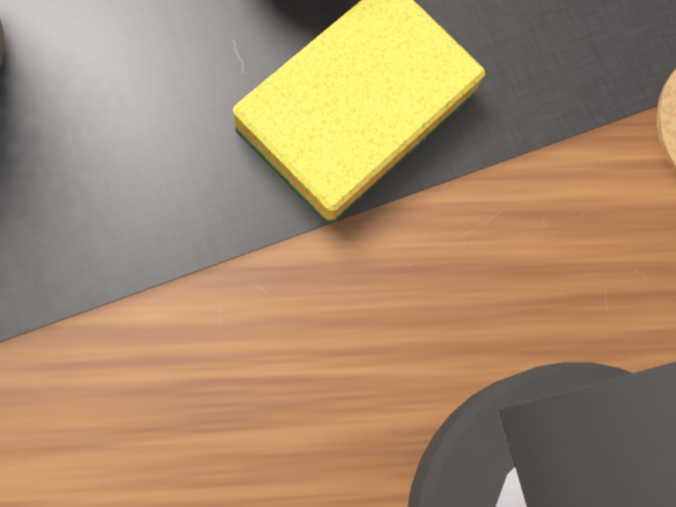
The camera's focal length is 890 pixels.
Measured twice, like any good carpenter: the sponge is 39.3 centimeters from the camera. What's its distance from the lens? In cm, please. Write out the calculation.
Distance from the camera ≈ 39.3 cm (from the question)
There's nothing to calculate: the depth is 39.3 cm.
